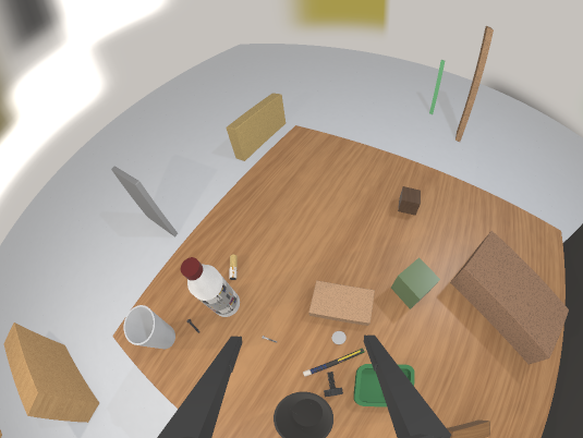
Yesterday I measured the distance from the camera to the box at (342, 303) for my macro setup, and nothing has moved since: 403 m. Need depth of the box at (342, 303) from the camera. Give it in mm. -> That 403 m doesn't fit this picture. I'd estimate 403 mm.
